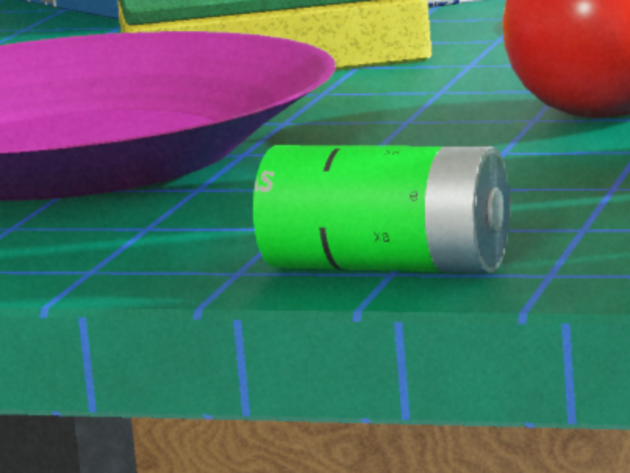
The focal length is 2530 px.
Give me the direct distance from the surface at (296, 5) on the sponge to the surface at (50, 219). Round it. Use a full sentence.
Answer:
Measured point to point, the surface at (296, 5) on the sponge and the surface at (50, 219) are 19 cm apart.
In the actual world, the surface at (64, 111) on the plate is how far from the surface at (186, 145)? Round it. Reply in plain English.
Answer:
Straight-line distance, the surface at (64, 111) on the plate to the surface at (186, 145): 12 cm.
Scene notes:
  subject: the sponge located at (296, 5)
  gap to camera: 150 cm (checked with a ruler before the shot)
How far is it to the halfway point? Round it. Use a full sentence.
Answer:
Going by the figure you gave, it's 75 cm.
